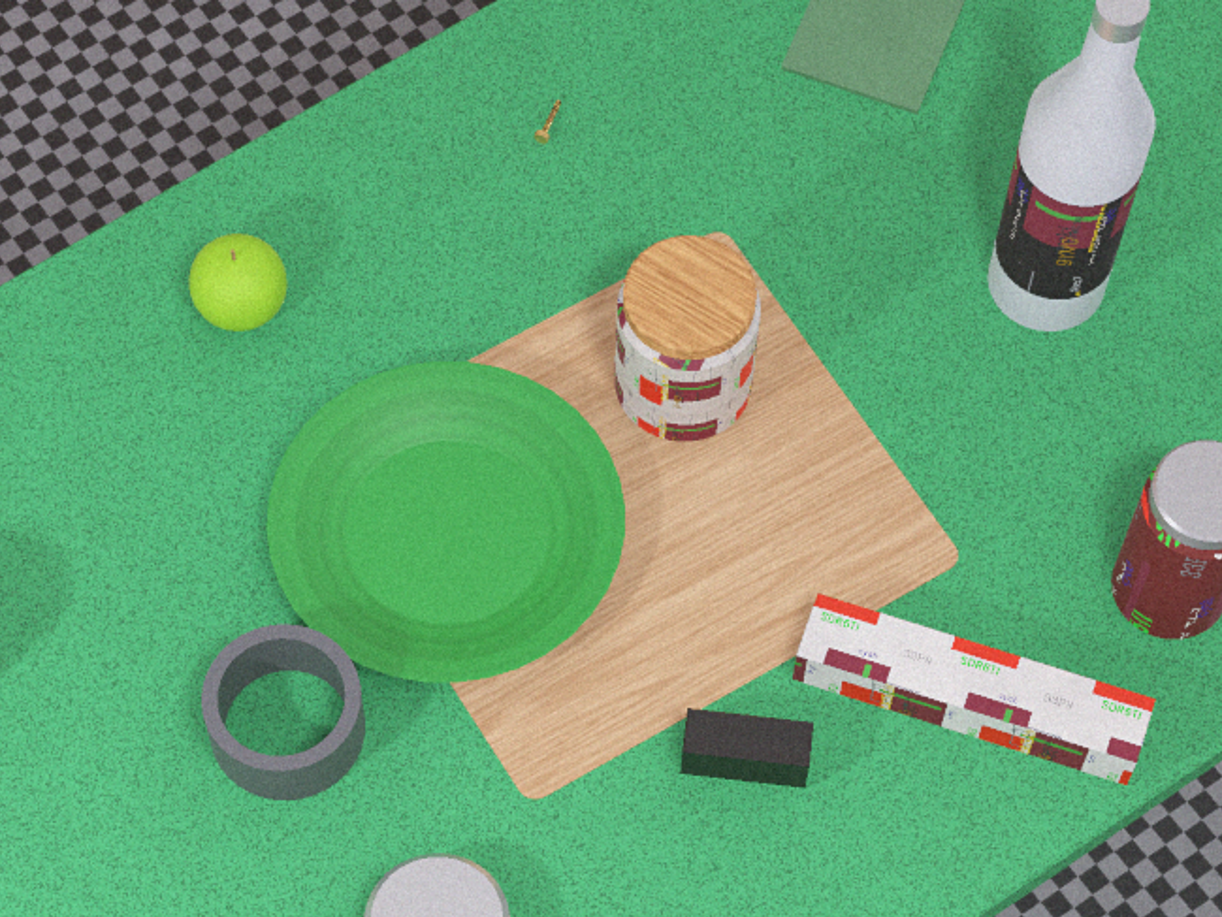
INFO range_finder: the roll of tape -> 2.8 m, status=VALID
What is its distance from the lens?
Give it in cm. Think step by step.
Depth = 280.0 cm (as stated)
No estimate is needed, so the answer is 280.0 cm.
